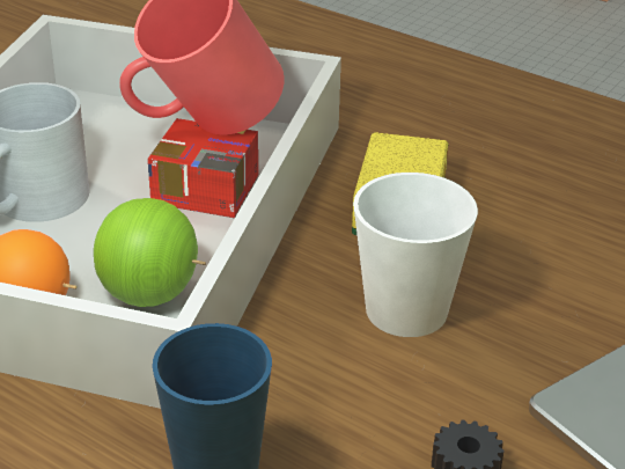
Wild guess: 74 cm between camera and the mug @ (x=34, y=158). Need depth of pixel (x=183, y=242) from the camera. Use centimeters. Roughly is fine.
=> 88
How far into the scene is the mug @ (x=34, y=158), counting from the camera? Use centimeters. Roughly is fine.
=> 96
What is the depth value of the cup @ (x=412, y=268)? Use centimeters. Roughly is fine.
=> 85
